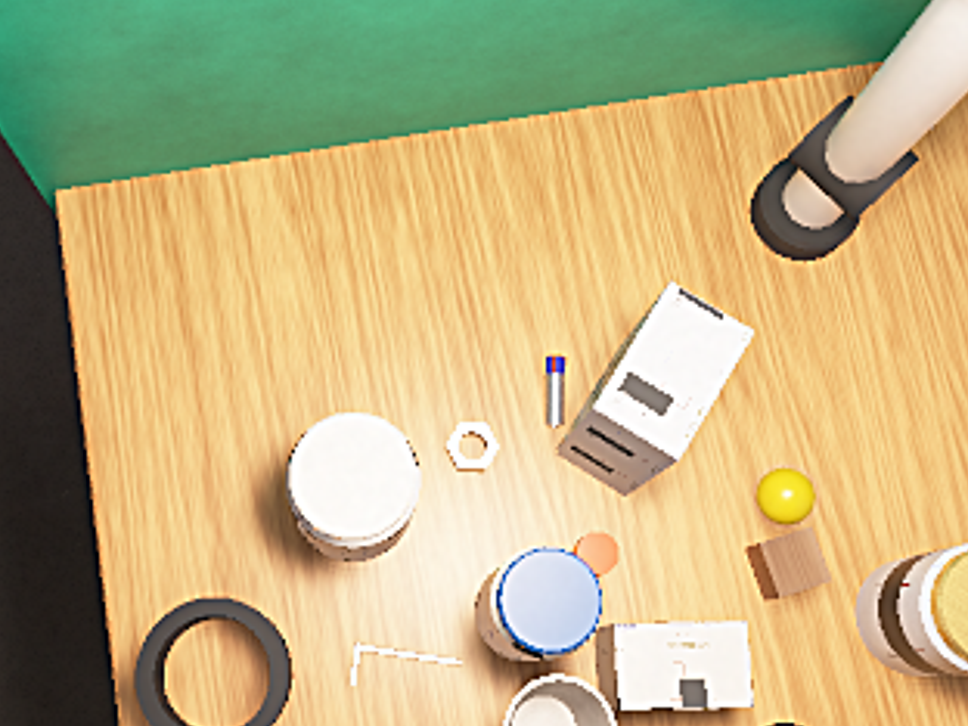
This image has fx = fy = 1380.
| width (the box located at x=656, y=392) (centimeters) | 6.2 |
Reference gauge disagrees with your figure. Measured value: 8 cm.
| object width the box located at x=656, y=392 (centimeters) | 8 |
